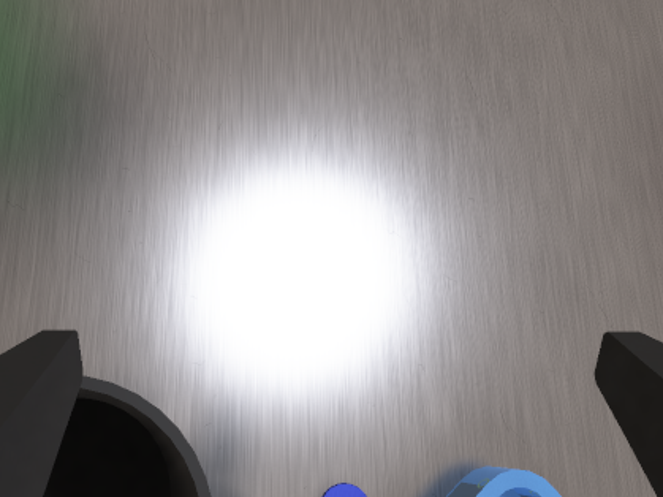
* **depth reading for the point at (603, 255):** 33.7 centimeters
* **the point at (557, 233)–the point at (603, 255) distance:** 2.7 centimeters
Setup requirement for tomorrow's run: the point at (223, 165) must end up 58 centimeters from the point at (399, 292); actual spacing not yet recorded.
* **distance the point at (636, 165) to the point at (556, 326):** 10.6 centimeters
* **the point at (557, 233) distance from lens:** 33.2 centimeters
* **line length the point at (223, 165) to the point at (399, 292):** 9.6 centimeters
